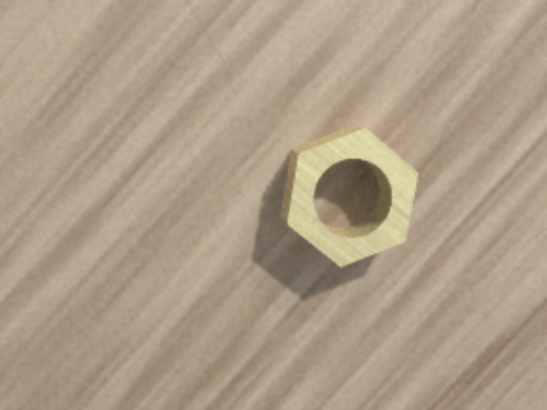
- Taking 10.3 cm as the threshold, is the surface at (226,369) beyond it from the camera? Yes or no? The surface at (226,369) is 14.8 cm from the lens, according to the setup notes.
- Yes
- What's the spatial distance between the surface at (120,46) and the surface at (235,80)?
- 1.9 cm
